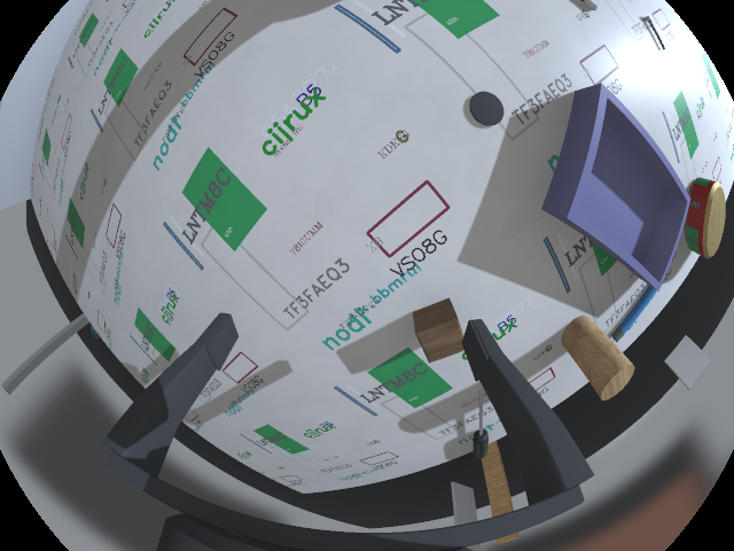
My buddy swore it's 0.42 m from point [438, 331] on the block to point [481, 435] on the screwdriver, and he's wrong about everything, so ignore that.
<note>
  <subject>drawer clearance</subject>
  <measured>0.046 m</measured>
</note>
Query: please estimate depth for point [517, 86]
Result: The range from the camera to point [517, 86] is 0.101 m.
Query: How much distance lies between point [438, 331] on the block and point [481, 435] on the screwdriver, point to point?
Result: The distance from point [438, 331] on the block to point [481, 435] on the screwdriver is 0.171 m.
